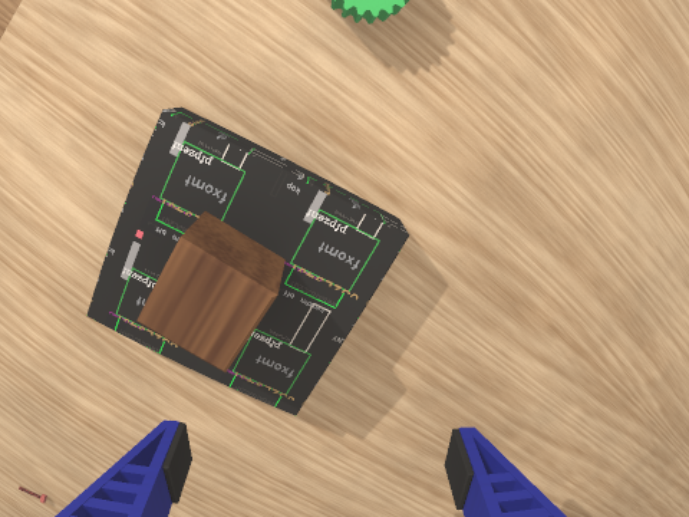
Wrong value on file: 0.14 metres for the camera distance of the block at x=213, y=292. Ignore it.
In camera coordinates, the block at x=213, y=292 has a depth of 0.154 metres.
